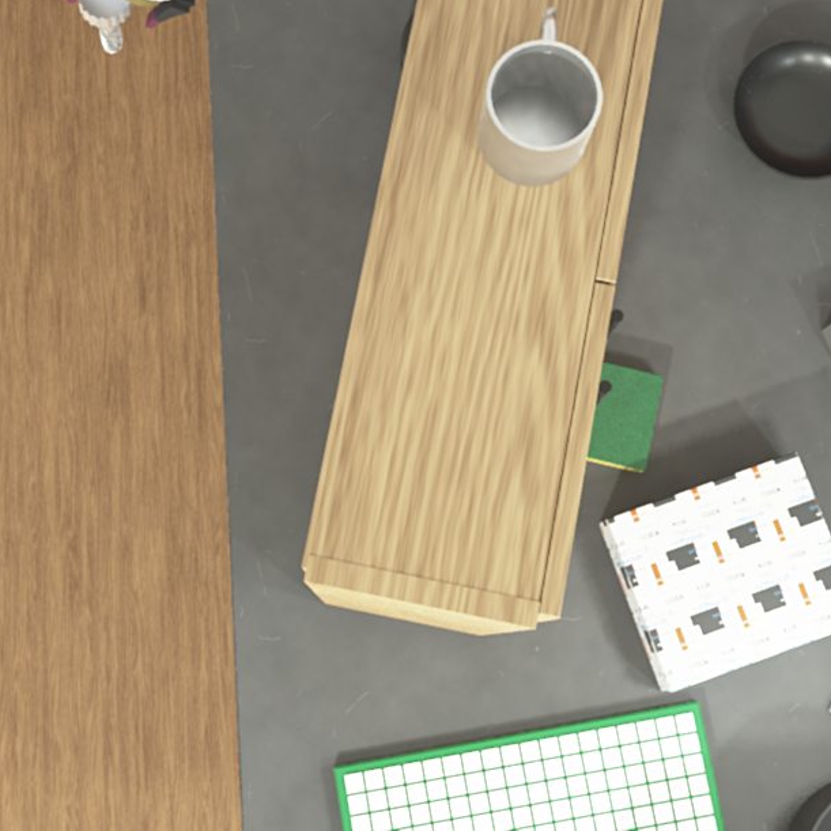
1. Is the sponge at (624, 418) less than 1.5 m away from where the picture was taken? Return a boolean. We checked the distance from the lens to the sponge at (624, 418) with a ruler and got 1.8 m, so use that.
false
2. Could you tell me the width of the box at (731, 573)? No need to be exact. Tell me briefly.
0.2 m wide.
